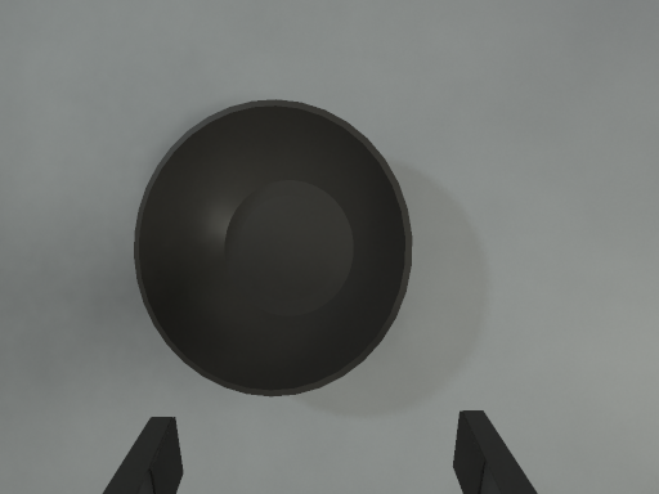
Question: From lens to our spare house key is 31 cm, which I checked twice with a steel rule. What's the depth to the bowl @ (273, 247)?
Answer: 23.4 cm

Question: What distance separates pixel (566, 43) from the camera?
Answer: 20.4 cm

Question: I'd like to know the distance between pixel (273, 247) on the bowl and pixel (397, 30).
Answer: 13.5 cm

